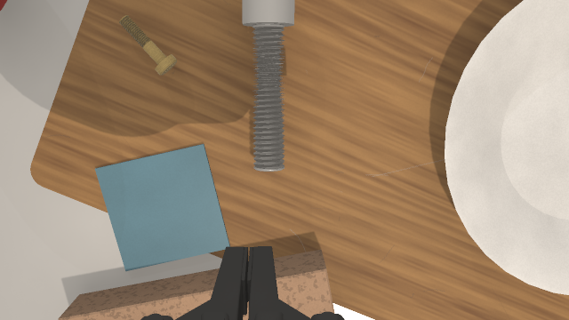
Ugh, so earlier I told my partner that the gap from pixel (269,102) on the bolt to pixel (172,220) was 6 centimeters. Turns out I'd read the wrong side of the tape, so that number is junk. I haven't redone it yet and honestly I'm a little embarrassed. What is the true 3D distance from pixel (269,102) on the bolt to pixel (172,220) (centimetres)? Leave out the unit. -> 8.4
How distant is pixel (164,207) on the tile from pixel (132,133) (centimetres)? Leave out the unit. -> 4.2
